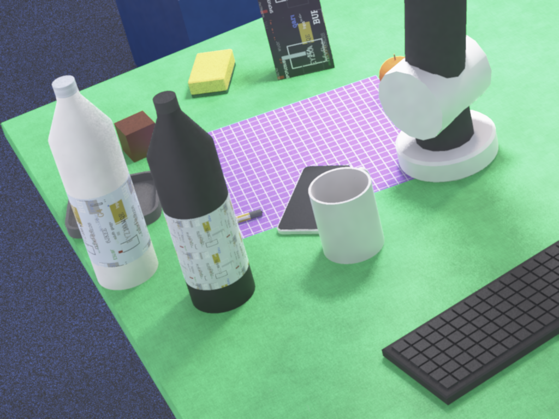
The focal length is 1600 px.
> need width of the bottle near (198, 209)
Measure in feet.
around 0.3 feet
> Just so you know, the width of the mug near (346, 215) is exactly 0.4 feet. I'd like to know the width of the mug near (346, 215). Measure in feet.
0.4 feet
